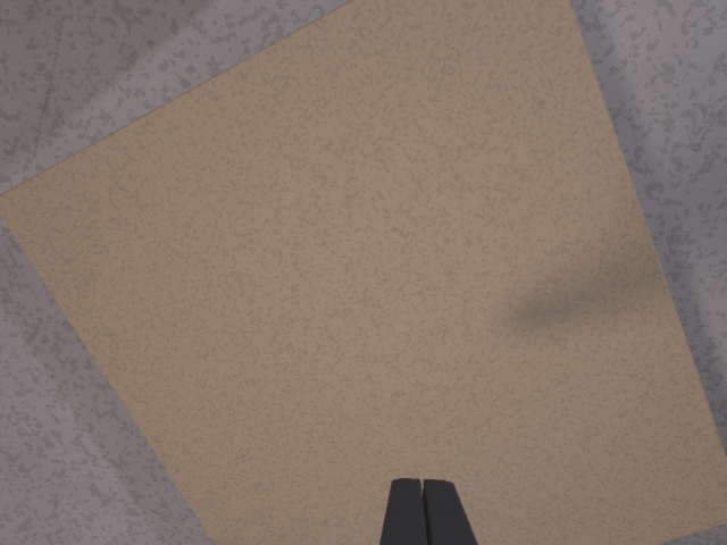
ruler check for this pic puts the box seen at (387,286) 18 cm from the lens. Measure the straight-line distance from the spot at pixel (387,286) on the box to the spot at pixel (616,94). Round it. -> 12 cm.
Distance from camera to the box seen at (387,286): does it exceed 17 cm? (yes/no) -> Yes.
